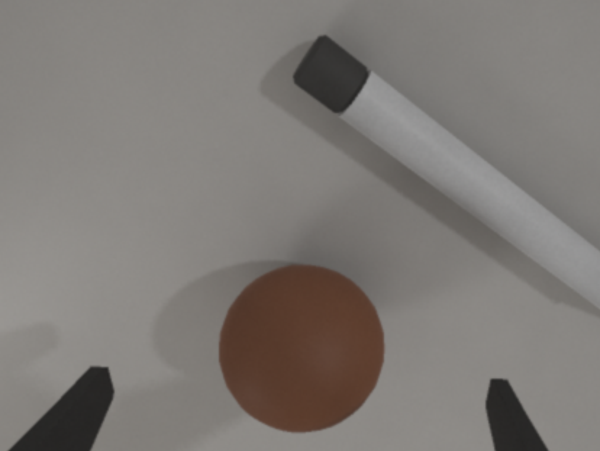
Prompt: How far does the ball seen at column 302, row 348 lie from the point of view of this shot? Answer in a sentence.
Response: Measured from the camera, the ball seen at column 302, row 348 is 0.114 meters away.

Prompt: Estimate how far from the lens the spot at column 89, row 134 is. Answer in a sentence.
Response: The z-distance from the camera to the spot at column 89, row 134 is 0.134 meters.

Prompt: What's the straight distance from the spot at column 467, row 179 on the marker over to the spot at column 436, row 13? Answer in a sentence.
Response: Taking depth into account, the spot at column 467, row 179 on the marker and the spot at column 436, row 13 are 0.034 meters apart.

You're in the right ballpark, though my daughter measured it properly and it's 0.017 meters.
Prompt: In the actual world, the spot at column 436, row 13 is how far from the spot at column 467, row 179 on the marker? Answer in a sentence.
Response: A straight line from the spot at column 467, row 179 on the marker to the spot at column 436, row 13 would be 0.017 meters long.

